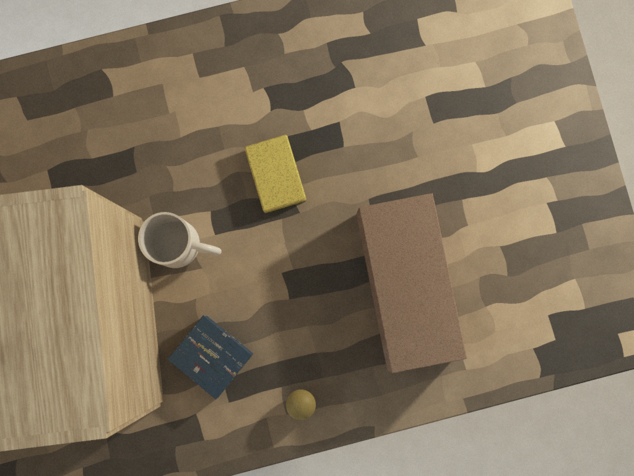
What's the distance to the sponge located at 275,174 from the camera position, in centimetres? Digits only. 114.4
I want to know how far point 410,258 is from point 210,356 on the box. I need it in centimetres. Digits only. 29.5
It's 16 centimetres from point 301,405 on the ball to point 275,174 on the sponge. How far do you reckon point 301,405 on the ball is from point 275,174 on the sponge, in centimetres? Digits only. 16
